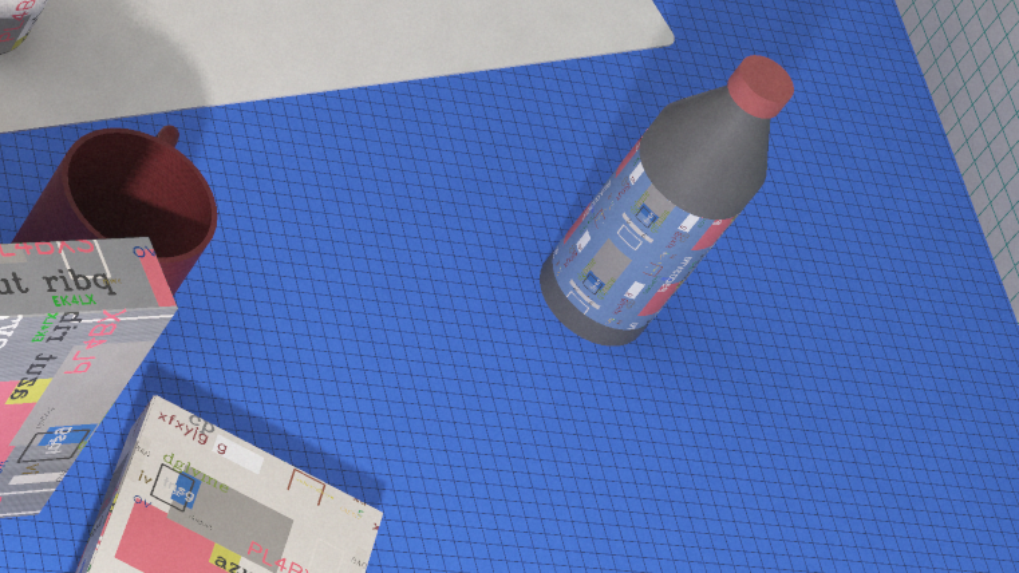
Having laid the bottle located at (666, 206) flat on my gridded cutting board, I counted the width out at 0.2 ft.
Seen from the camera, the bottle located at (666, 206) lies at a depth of 6.3 ft.
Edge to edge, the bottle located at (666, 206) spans 0.2 ft.
